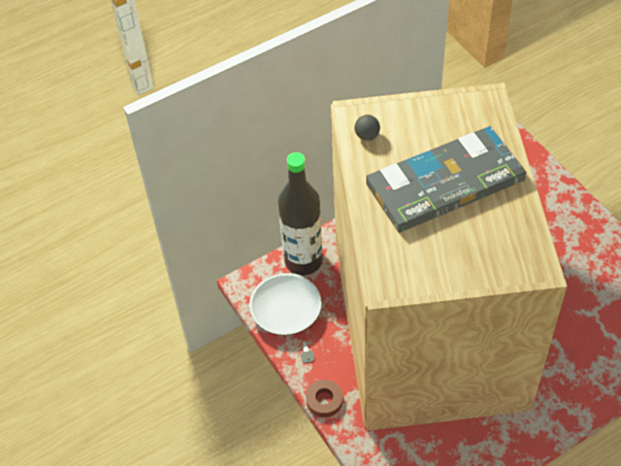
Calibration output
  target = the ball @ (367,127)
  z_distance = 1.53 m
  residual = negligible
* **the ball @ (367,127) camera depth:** 1.53 m
